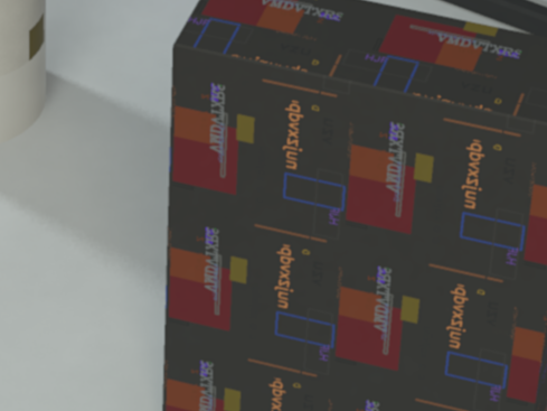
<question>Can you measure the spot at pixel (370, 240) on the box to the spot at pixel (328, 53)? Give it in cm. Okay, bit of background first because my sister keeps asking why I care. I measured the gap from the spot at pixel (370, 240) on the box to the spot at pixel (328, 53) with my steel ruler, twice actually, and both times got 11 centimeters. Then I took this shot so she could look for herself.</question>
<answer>11 centimeters</answer>
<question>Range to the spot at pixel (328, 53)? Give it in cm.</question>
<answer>roughly 150.5 centimeters</answer>
